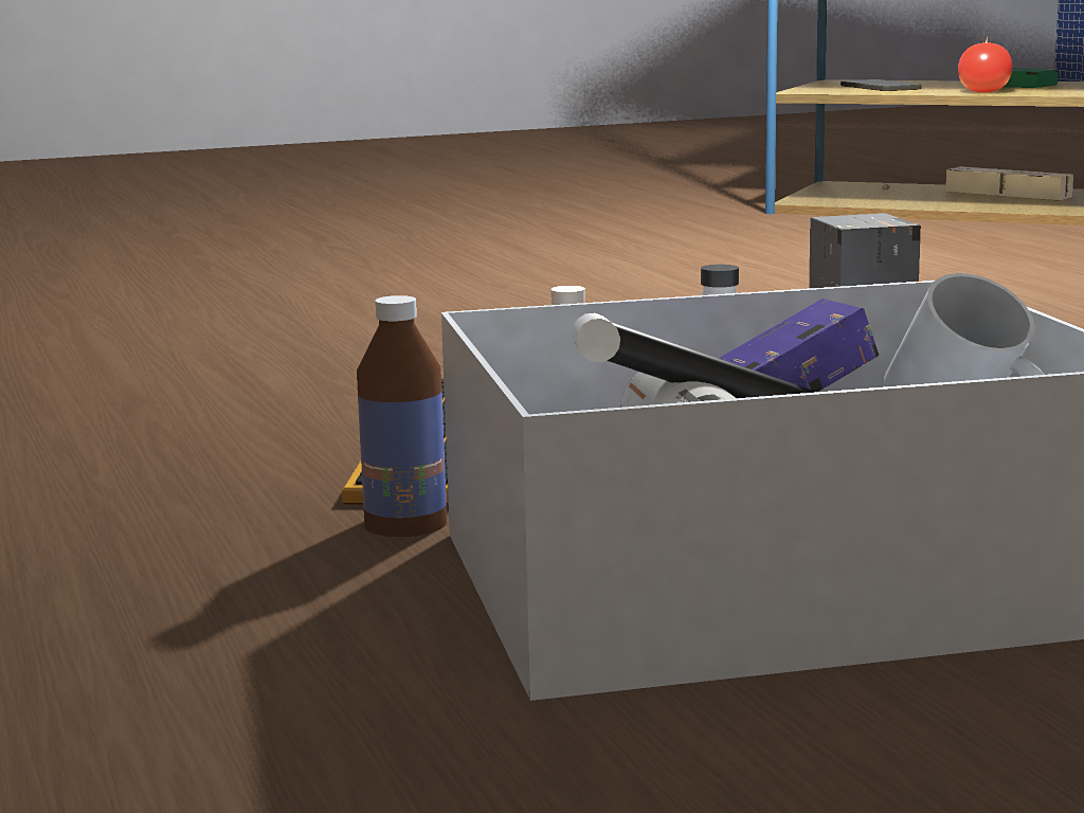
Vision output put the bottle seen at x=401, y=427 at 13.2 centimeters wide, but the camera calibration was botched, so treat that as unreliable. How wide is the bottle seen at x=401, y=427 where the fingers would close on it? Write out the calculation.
Depth ≈ 124.8 cm
Endpoints: (359, 418), (442, 414)
Span in pixels = sqrt((442 - 359)^2 + (418 - 414)^2) = 83 px
Focal length ≈ 1690 px
True span = depth * span in pixels / focal length = 124.8 * 83 / 1690 = 6.1 cm
